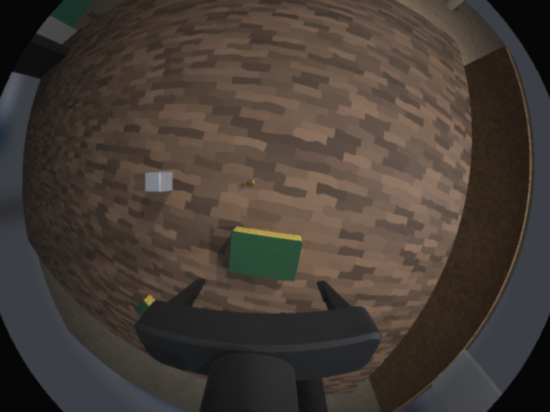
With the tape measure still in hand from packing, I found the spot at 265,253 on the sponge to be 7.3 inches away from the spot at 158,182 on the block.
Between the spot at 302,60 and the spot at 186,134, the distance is 8.7 inches.
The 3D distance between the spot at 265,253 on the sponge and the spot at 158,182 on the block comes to 7.3 inches.
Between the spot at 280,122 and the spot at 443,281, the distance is 22.9 inches.
